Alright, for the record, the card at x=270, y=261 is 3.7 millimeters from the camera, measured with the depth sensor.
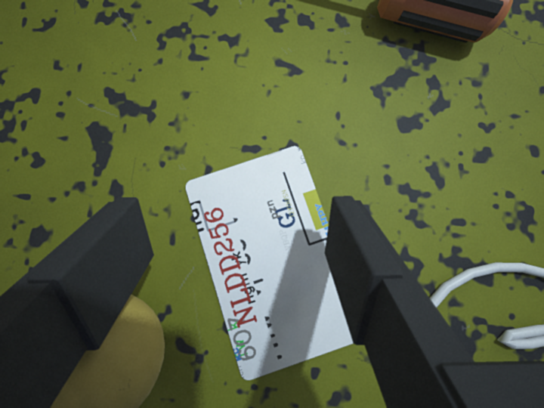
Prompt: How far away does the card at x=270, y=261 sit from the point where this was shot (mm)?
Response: Roughly 106 millimeters. The 3.7 millimeters figure must have the wrong number or unit.

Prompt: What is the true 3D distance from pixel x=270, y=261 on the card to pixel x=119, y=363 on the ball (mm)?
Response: ~59 millimeters

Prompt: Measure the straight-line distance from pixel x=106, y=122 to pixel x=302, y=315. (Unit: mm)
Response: ~123 millimeters

